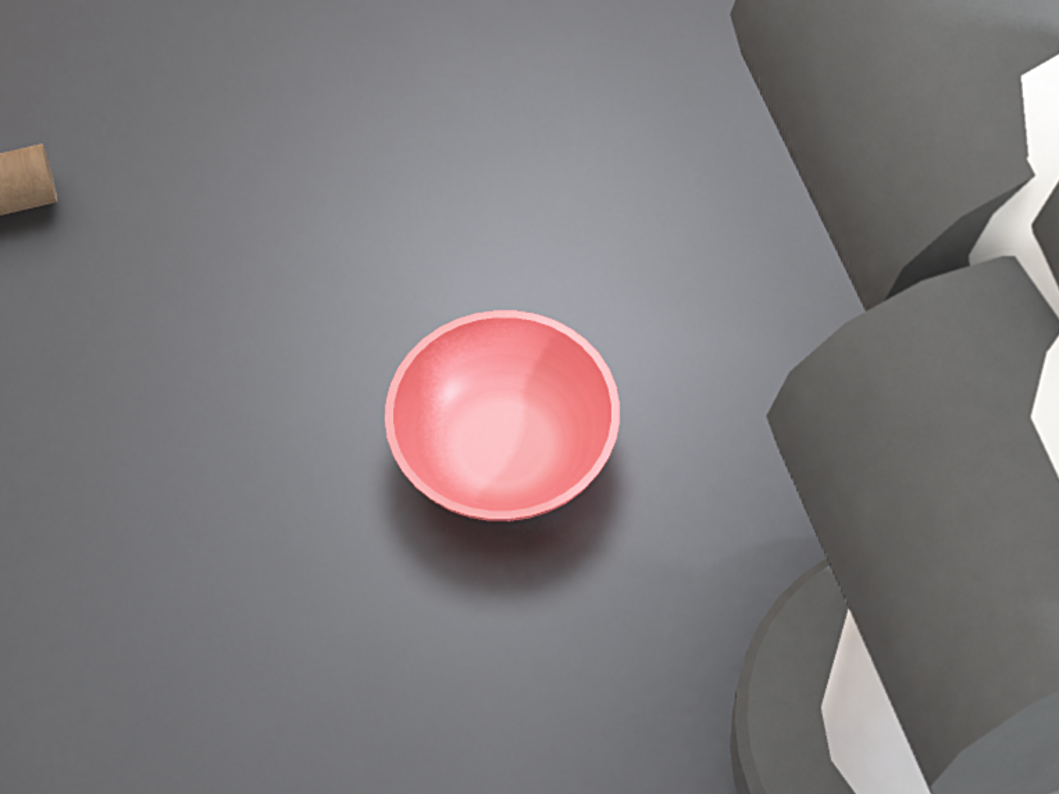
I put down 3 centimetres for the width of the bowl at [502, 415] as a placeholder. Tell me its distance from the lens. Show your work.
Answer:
Actual span ≈ 8.4 cm
Edge pixels: (424, 492), (580, 337)
Apparent span = sqrt((580 - 424)^2 + (492 - 337)^2) = 220 px
Focal length ≈ 2180 px
Distance = focal length * actual span / apparent span = 2180 * 8.4 / 220 = 83.2 cm
